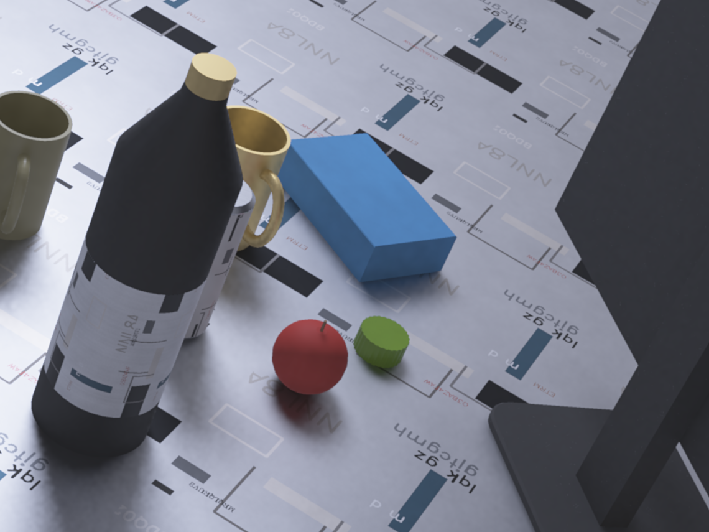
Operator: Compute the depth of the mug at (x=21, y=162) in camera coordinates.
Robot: 1.46 m from the camera.
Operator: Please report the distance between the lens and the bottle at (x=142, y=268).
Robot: The bottle at (x=142, y=268) sits about 1.27 m away.
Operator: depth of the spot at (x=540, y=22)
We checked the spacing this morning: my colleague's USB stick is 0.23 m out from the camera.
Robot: Depth: 2.16 m.
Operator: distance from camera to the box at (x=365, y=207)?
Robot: 1.66 m from the camera.
